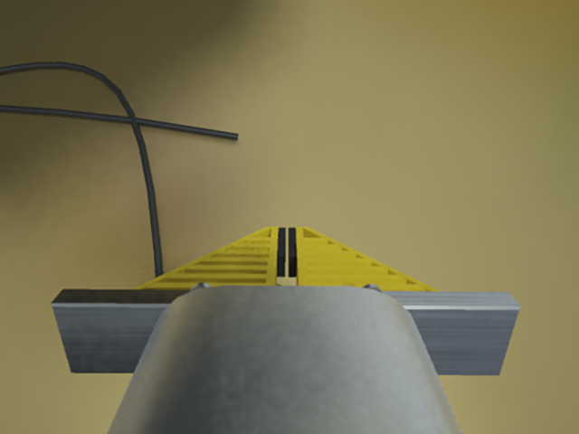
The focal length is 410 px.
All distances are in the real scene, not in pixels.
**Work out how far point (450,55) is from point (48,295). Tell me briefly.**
Roughly 37 centimeters in a straight line.

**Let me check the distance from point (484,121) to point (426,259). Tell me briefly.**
About 13.8 centimeters.

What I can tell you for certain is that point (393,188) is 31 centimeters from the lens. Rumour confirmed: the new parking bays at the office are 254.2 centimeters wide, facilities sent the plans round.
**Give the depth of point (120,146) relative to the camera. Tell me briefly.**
The camera is 30.3 centimeters from point (120,146).

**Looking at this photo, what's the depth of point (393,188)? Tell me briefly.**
The depth is 31 centimeters.

